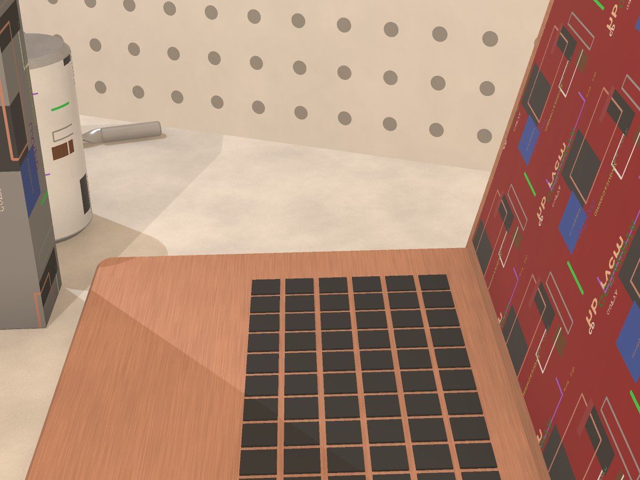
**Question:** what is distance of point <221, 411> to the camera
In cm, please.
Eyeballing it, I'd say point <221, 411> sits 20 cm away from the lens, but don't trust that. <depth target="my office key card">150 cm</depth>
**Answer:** 49.1 cm or so.

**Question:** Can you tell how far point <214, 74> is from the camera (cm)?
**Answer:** I'd say 112.9 cm.

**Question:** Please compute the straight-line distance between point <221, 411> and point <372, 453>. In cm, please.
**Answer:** About 7.6 cm apart.

